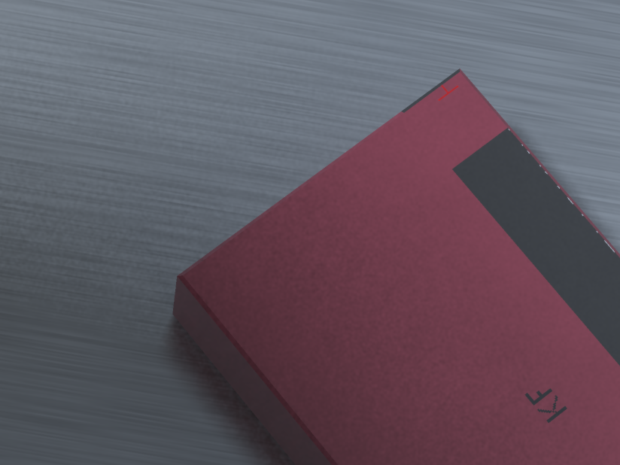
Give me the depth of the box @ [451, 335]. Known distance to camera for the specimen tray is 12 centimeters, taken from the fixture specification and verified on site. 61 centimeters
